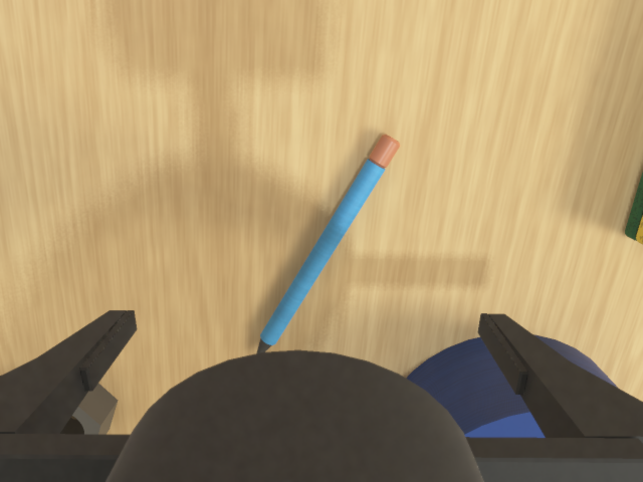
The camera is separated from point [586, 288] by 18.7 centimeters.
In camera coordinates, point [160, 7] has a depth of 15.5 centimeters.
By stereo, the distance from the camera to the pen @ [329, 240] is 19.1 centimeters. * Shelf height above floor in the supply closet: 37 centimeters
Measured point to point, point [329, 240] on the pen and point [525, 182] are 8.7 centimeters apart.
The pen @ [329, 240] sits 19.1 centimeters from the camera.
